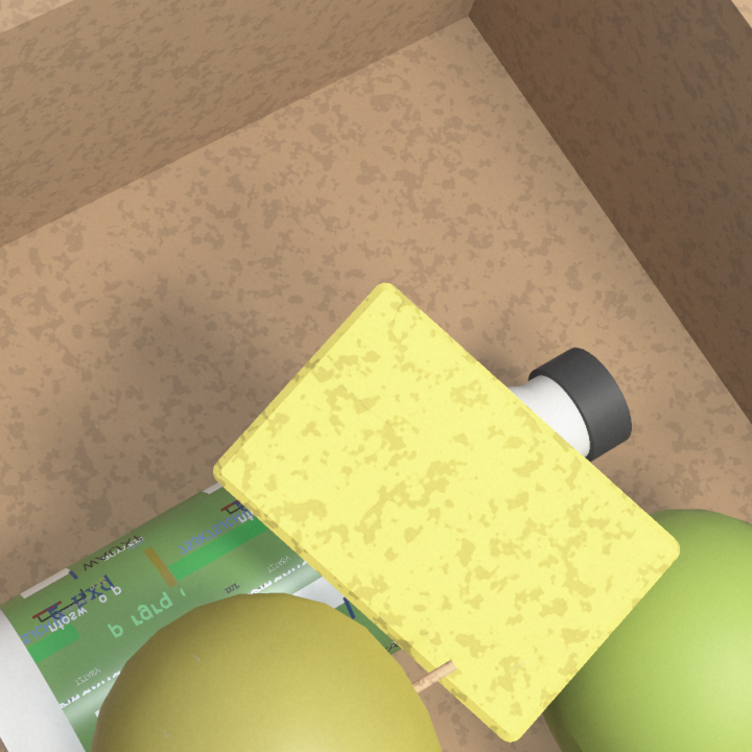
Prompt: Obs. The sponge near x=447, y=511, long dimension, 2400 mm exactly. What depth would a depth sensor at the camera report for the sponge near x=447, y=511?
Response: 379 mm

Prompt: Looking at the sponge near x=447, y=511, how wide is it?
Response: 60 mm

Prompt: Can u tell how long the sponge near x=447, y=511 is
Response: I think there's been a mix-up: it looks like 93 mm, not 2400 mm.

